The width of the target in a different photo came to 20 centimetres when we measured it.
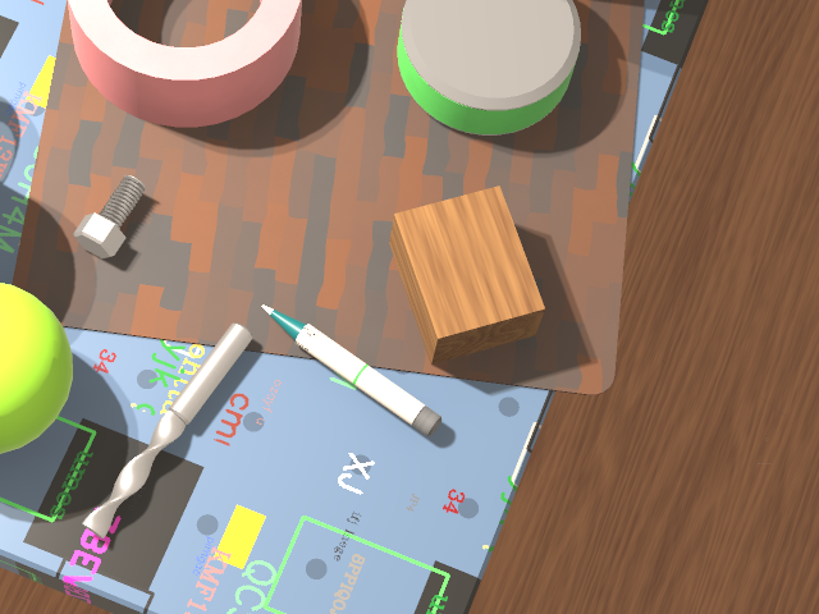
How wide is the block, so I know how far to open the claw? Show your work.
Depth ≈ 99.2 cm
Endpoints: (406, 294), (524, 254)
Apparent size = √((524 − 406)² + (294 − 254)²) = 125 px
Focal length ≈ 2190 px
Physical size = depth × apparent size ÷ focal length = 99.2 × 125 ÷ 2190 = 5.7 cm
